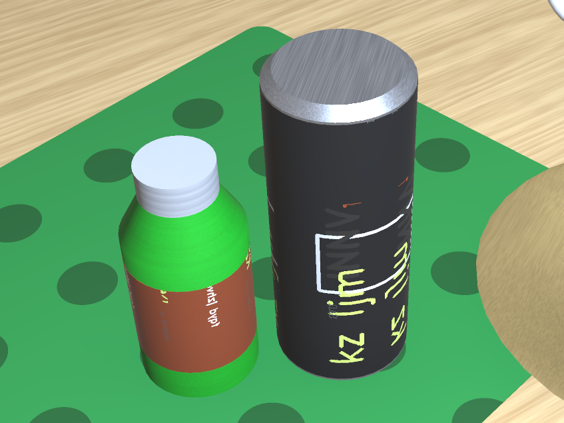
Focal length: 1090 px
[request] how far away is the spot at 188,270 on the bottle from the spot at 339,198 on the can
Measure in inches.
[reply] 2.4 in.
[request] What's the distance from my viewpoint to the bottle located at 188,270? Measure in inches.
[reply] 15.1 in.
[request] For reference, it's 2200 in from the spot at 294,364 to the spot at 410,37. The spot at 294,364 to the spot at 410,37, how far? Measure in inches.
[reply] That 2200 in doesn't fit this picture. I'd estimate 9.9 in.
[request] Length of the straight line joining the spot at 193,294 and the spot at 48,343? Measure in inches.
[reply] 3.7 in.
